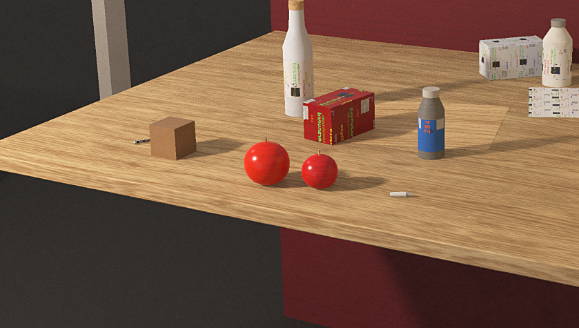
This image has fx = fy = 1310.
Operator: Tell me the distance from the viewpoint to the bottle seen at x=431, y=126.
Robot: 7.7 feet
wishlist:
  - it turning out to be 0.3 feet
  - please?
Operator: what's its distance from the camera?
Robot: 7.7 feet
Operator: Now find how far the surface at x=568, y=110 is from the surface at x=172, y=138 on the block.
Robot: 2.6 feet
